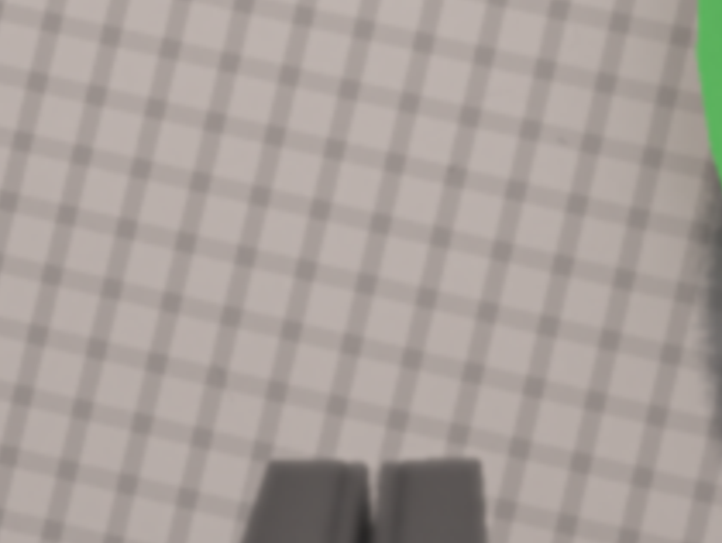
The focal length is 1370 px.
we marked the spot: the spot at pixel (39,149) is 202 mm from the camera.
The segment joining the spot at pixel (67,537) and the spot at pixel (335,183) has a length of 62 mm.
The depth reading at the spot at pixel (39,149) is 202 mm.
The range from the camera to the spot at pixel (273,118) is 197 mm.
